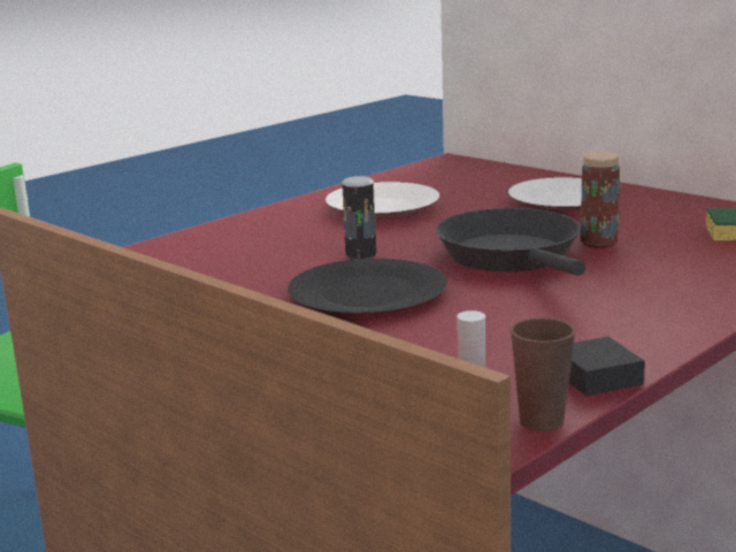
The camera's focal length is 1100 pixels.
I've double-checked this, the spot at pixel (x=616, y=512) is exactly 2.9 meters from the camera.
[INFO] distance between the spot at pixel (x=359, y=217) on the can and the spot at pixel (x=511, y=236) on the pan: 0.33 meters
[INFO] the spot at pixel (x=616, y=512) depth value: 2.9 meters
